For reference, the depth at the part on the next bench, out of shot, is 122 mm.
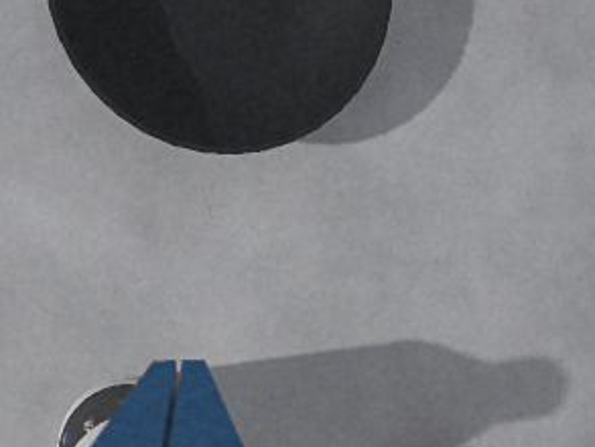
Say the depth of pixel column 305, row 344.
452 mm.
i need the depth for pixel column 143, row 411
117 mm.
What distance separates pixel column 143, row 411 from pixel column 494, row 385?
388 mm.
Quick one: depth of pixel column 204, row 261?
439 mm.
